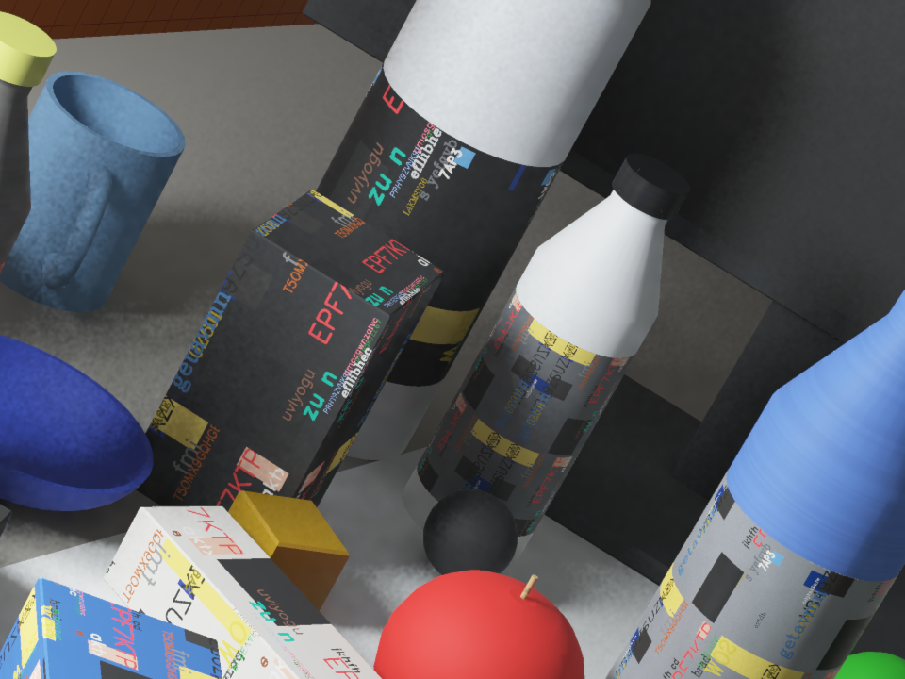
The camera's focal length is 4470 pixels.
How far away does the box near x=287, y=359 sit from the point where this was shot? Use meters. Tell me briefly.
Maybe 1.78m.
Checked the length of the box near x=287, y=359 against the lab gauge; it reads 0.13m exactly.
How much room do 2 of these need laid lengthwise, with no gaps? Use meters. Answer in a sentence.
It works out to 0.26m.
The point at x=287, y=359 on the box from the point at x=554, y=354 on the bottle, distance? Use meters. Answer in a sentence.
It comes to 0.14m.
